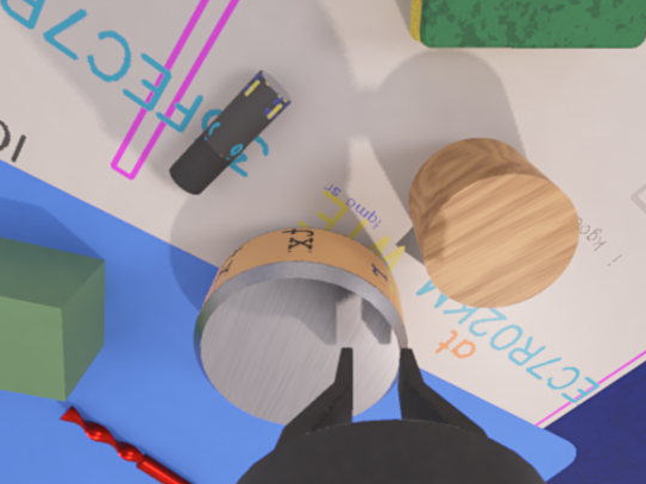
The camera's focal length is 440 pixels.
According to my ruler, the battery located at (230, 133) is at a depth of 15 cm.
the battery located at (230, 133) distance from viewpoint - 15 cm
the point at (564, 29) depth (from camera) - 12 cm
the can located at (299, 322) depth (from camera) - 16 cm
